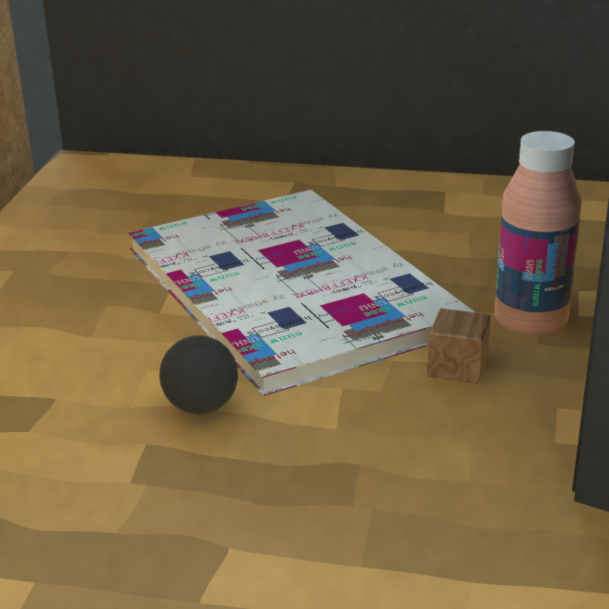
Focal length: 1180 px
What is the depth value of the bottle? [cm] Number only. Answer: 67.9
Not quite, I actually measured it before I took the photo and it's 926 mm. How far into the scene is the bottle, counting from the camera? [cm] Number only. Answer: 92.6
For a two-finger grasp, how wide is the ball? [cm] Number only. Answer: 5.6
